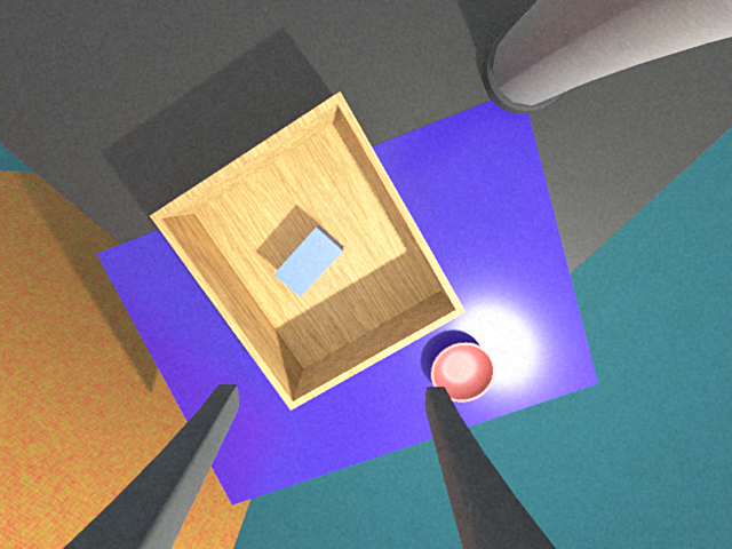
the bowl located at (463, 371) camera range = 48 cm
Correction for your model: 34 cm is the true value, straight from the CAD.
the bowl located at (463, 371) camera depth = 34 cm
